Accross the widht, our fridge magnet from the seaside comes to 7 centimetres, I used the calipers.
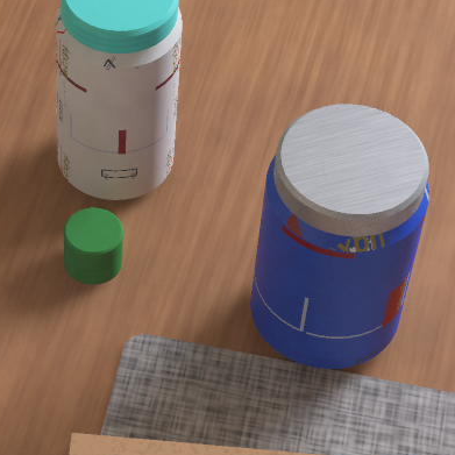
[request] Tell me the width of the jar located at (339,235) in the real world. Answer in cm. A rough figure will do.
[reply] 7
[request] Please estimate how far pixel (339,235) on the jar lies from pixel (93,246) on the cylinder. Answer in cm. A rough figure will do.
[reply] 14
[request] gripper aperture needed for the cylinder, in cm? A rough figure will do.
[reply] 3
